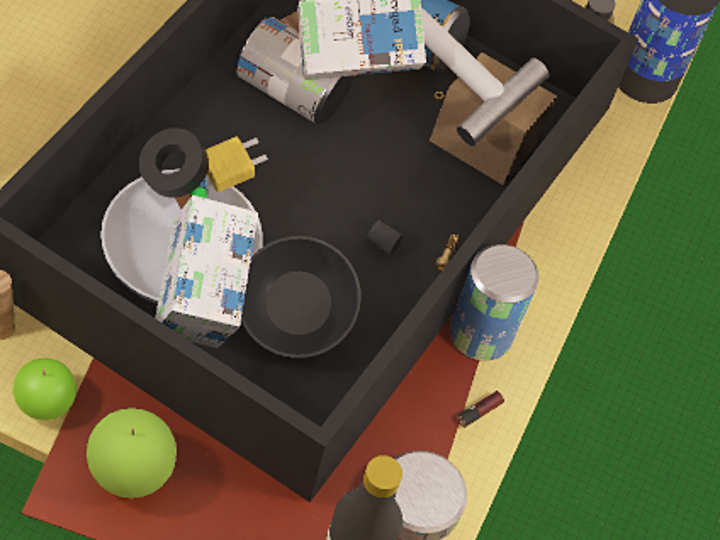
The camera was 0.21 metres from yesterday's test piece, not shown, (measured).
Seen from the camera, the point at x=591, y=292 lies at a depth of 2.6 metres.
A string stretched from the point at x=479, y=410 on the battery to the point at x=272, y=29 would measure 0.5 metres.
